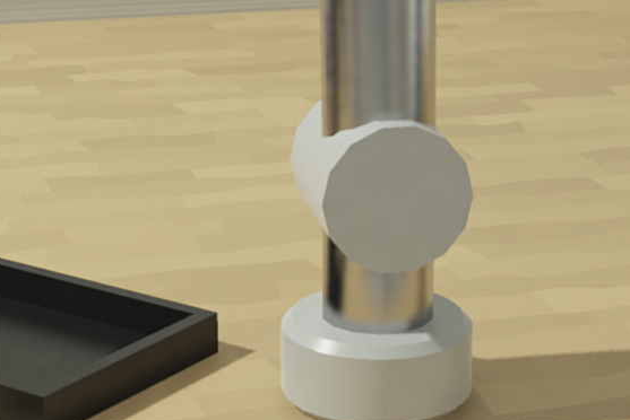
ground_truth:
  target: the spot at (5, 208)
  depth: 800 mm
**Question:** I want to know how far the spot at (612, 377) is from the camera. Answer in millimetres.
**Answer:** 623 mm

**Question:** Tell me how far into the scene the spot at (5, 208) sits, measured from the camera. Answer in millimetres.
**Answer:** 800 mm

